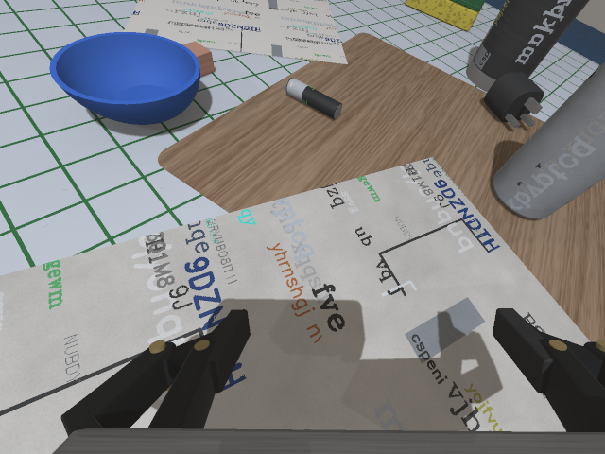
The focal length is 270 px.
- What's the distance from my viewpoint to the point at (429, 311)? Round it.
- 15 cm
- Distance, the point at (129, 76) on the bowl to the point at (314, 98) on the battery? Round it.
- 14 cm
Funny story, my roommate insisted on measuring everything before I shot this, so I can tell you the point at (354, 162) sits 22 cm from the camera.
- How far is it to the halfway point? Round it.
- 11 cm
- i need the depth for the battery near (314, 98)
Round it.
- 24 cm
